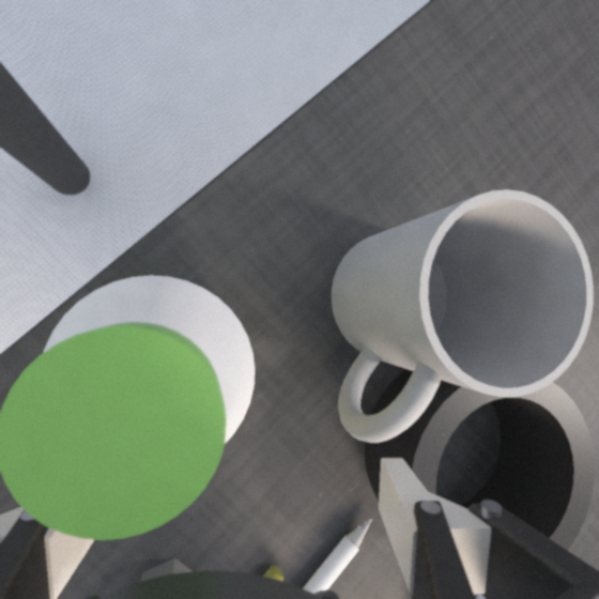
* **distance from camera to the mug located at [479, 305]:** 20 centimeters
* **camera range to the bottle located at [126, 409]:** 6 centimeters
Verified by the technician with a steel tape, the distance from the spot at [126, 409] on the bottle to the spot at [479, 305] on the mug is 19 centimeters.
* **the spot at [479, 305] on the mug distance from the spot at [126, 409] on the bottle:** 19 centimeters
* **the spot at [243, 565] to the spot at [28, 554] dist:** 15 centimeters
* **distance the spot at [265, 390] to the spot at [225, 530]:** 7 centimeters
